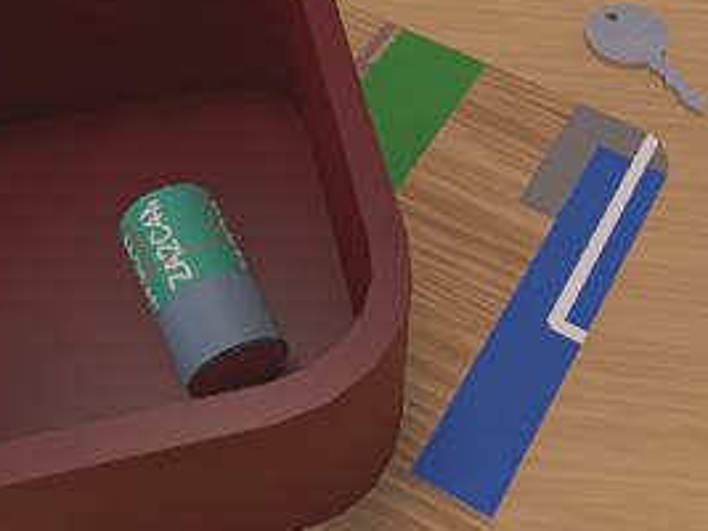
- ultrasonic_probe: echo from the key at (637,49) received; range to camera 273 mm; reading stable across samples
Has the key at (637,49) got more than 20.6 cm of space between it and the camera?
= yes
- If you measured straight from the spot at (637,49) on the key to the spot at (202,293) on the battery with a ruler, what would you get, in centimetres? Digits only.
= 16.9
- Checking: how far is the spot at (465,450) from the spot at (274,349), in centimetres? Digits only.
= 5.4
